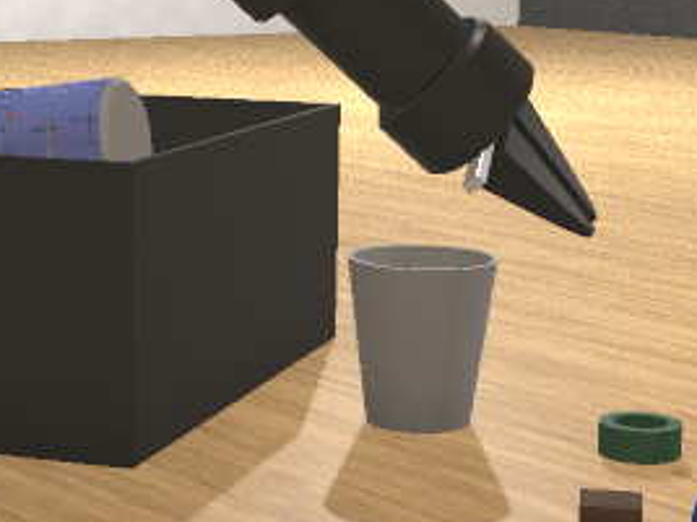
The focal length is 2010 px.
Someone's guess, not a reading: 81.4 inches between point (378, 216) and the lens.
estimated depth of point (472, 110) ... 36.5 inches
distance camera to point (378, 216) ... 80.6 inches
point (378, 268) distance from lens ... 46.2 inches
